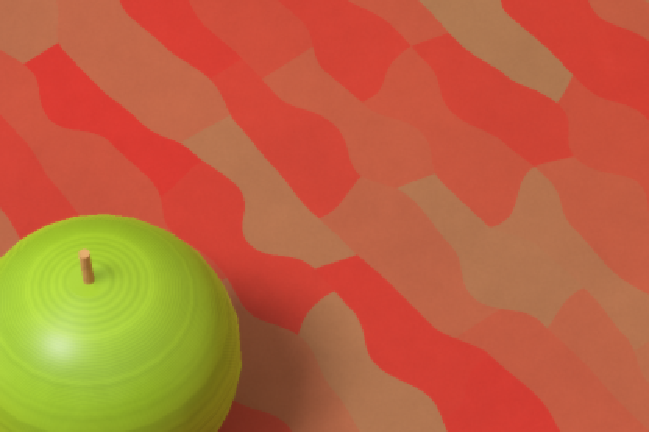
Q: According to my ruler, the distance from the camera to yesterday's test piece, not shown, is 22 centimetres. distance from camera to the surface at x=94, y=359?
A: It's roughly 69.8 centimetres from the lens.
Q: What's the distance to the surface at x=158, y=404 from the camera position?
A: I'd estimate 70.2 centimetres.
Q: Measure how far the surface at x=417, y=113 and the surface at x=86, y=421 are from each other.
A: Just about 14.5 centimetres.
